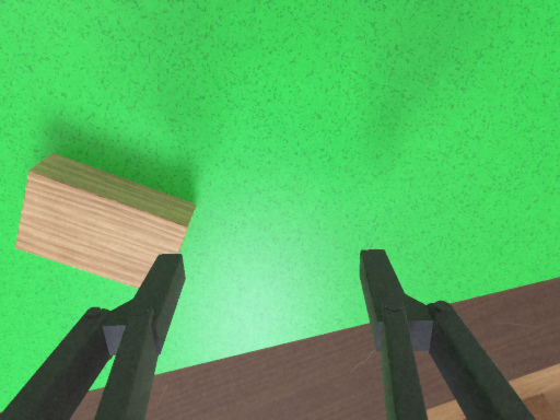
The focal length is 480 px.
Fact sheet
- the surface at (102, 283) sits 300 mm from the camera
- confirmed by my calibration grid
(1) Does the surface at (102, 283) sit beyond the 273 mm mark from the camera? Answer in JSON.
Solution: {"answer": true}
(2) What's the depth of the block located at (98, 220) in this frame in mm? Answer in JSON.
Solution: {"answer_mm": 249}
